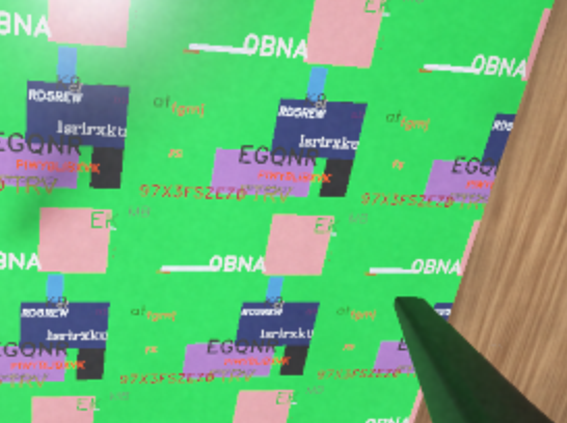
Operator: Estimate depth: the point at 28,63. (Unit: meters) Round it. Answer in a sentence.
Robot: The z-distance from the camera to the point at 28,63 is 0.13 m.
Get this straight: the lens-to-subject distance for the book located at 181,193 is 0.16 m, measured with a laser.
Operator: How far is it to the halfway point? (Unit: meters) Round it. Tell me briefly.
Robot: That comes to 0.08 m.
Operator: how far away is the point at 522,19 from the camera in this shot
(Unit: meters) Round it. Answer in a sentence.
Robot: Along the camera's viewing axis, the point at 522,19 is 0.17 m out.
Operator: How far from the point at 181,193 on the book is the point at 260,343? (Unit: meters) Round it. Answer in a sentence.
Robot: A straight line from the point at 181,193 on the book to the point at 260,343 would be 0.06 m long.
